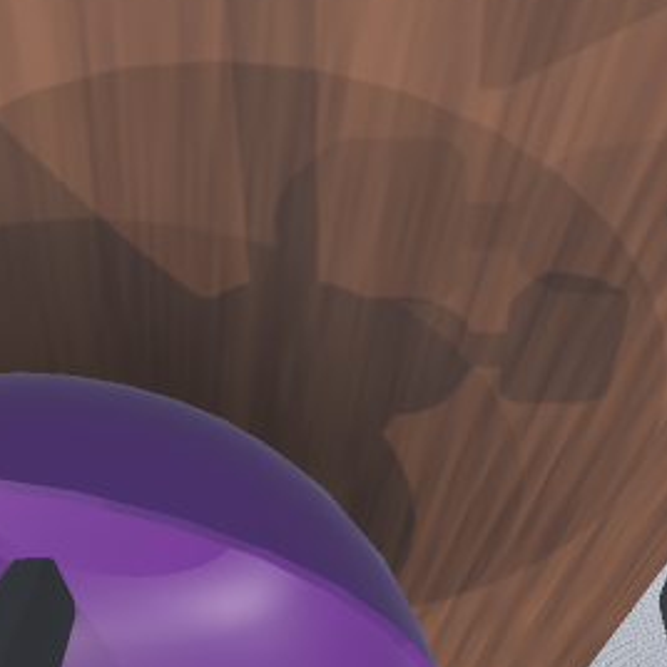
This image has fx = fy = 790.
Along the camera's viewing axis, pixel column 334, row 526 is 16 centimeters out.
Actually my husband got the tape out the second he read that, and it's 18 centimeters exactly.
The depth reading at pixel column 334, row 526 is 18 centimeters.
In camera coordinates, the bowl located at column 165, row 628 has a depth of 30 centimeters.
